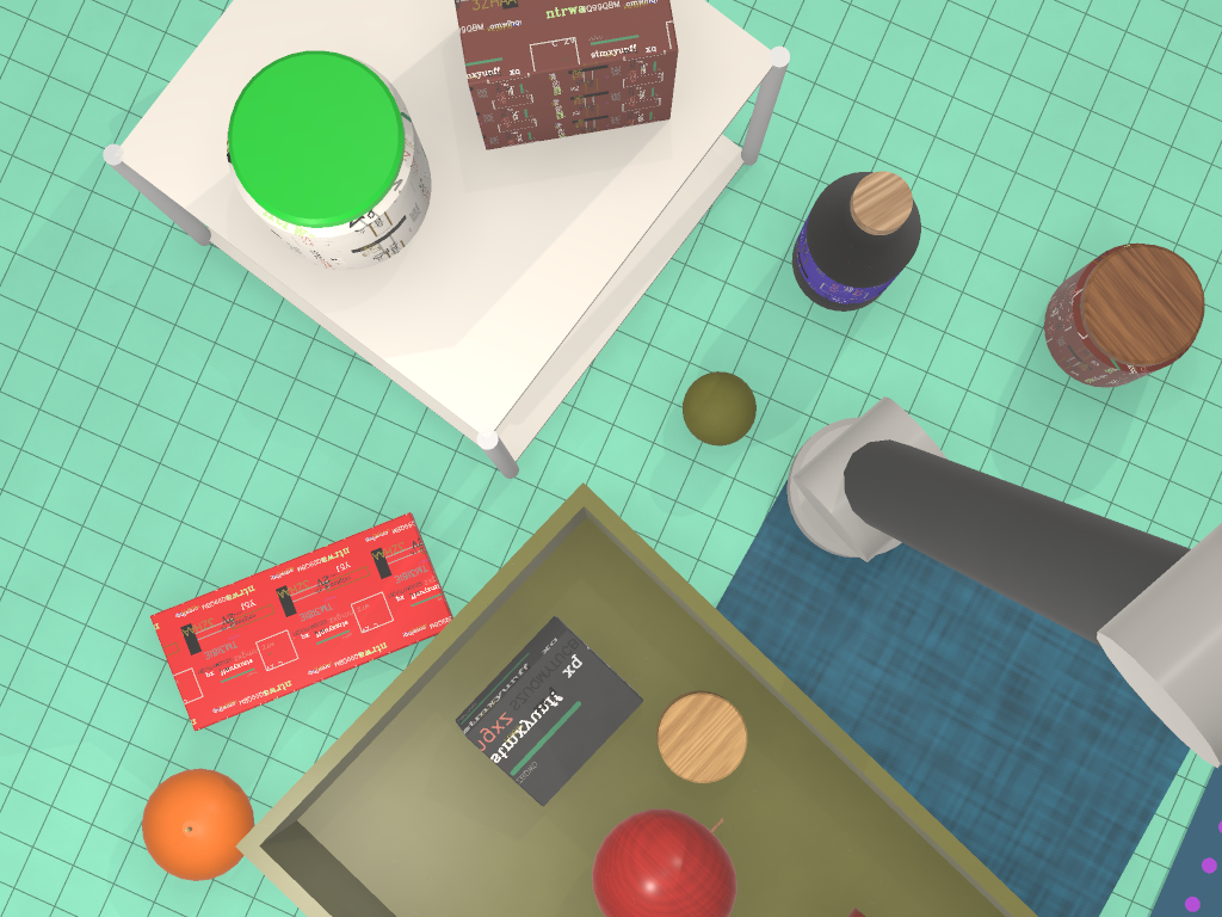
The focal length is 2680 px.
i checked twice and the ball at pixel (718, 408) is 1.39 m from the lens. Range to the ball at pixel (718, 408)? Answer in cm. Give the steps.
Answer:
Depth ~ 139.0 cm (as stated)
No estimate is needed, so the answer is 139.0 cm.
